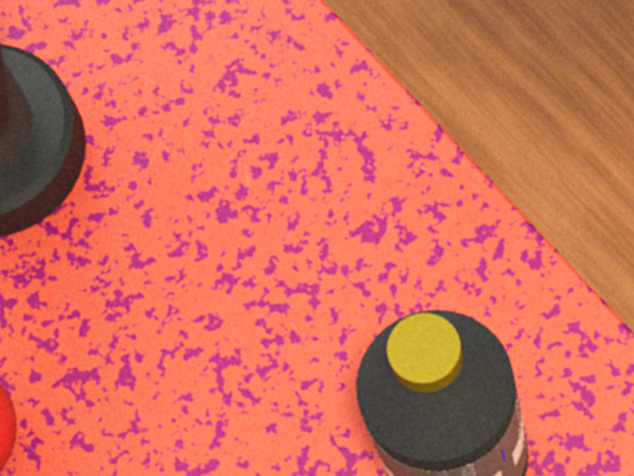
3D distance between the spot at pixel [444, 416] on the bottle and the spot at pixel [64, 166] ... 27.8 cm
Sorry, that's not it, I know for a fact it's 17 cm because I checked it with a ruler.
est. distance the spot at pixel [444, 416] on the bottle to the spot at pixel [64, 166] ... 17 cm
